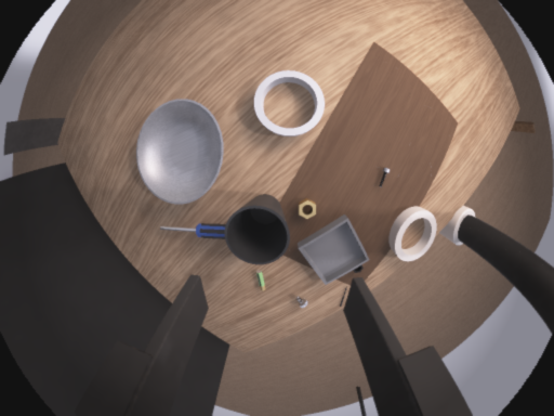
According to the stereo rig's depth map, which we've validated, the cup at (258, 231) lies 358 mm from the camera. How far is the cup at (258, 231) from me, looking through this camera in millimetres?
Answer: 358 mm
